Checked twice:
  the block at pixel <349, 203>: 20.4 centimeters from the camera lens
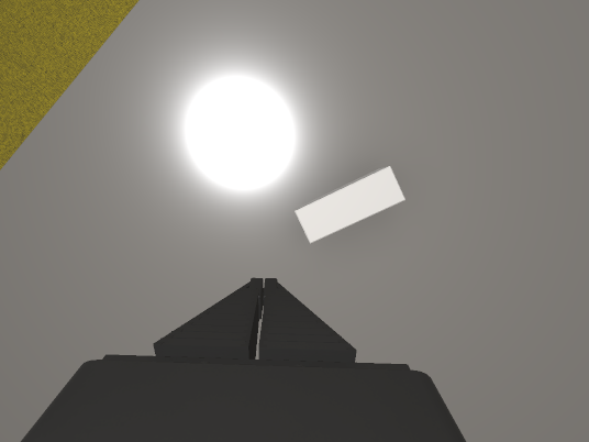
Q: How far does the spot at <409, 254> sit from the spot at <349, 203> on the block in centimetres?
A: approx. 7.7 centimeters
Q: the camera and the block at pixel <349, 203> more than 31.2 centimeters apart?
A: no
